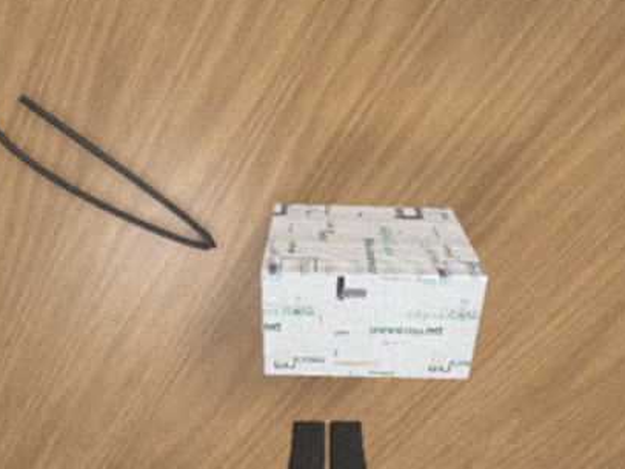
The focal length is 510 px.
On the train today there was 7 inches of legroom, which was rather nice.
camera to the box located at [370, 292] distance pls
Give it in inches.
About 8 inches.

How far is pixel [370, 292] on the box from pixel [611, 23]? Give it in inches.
About 6 inches.

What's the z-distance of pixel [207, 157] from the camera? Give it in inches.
About 10 inches.

